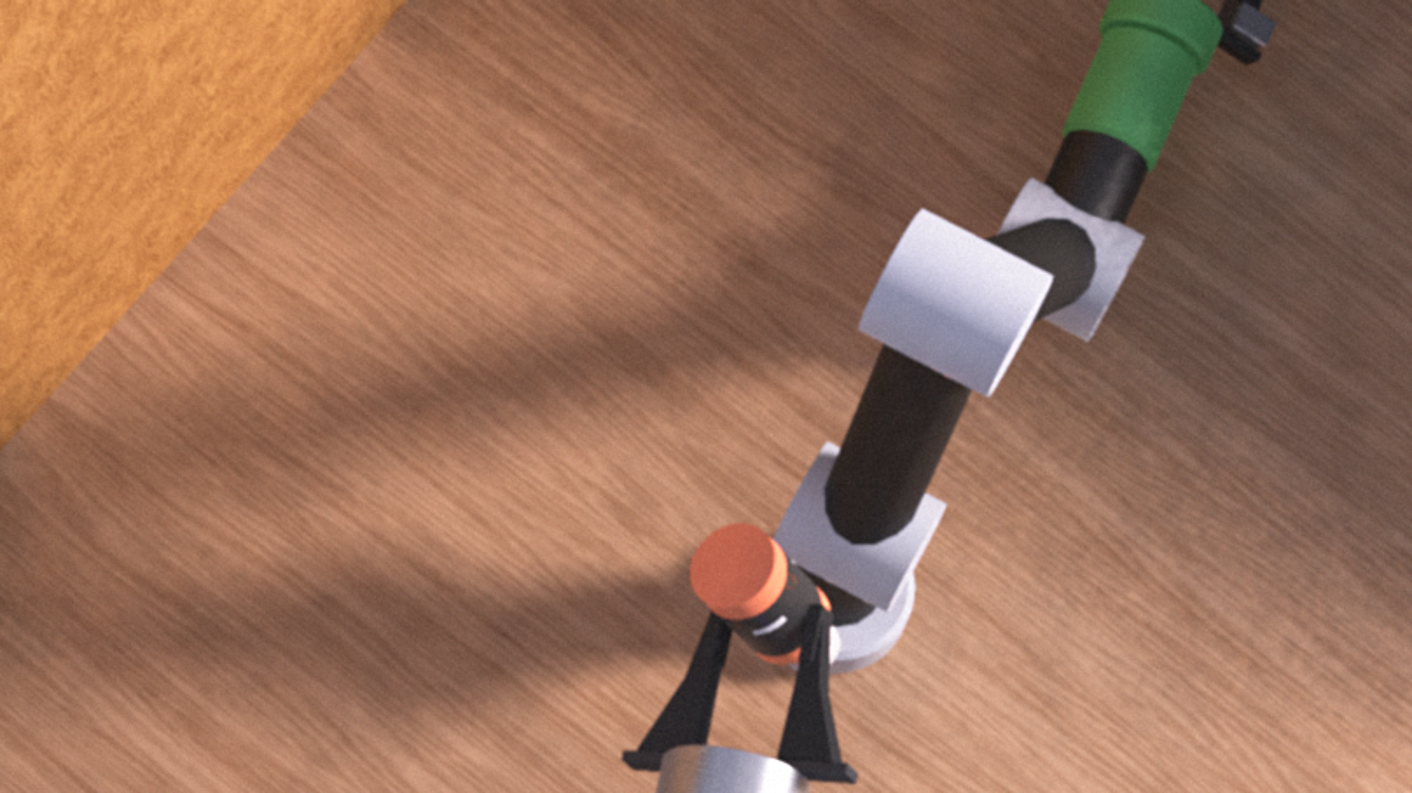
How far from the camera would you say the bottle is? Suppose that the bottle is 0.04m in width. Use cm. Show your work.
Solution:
Real size ≈ 4.0 cm (from the question)
Edges: (729, 626), (792, 563)
Size in pixels = √((792 − 729)² + (626 − 563)²) = 89 px
Focal length ≈ 3940 px
Depth = focal length × real size / size in pixels = 3940 × 4.0 / 89 = 177.1 cm
